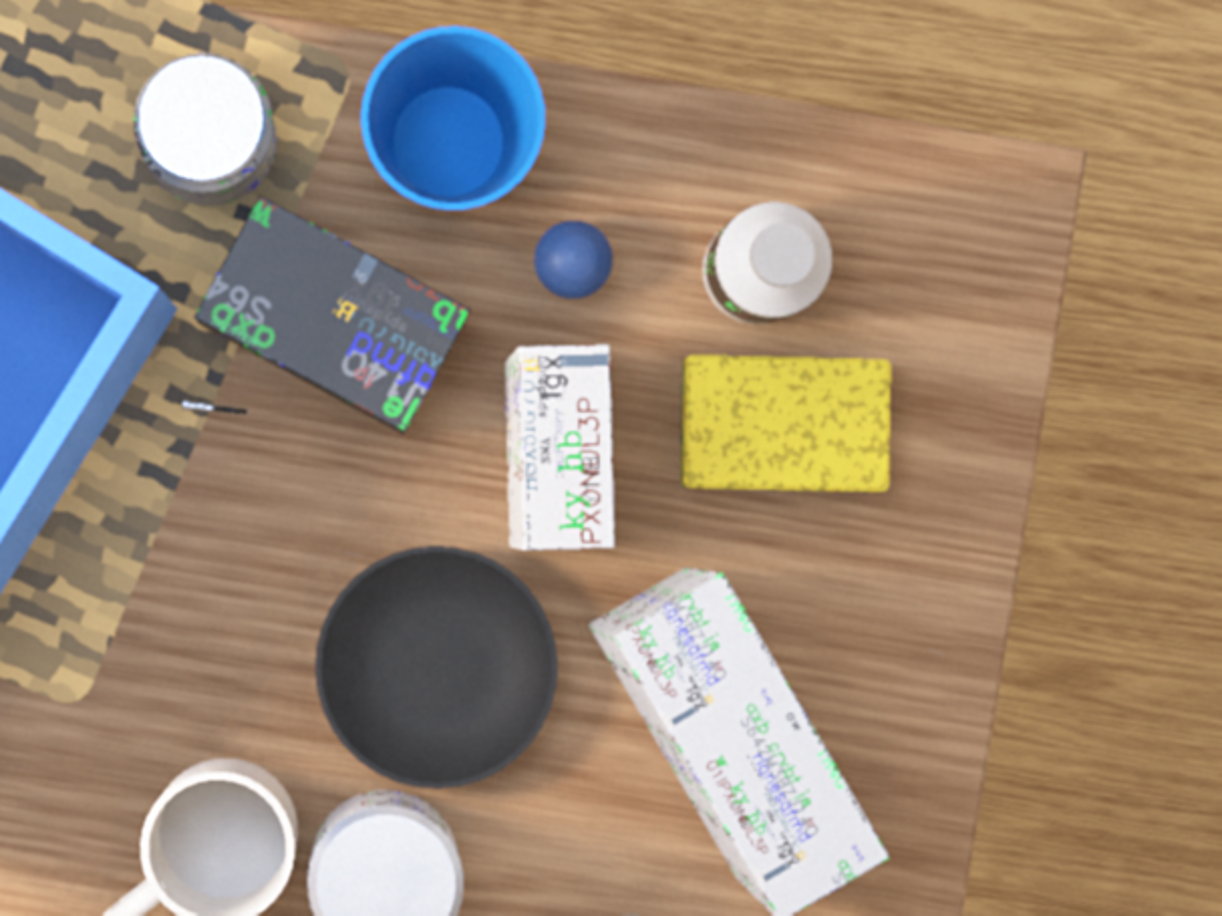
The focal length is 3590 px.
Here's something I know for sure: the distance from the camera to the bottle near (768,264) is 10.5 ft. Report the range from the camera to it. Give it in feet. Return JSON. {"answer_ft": 10.5}
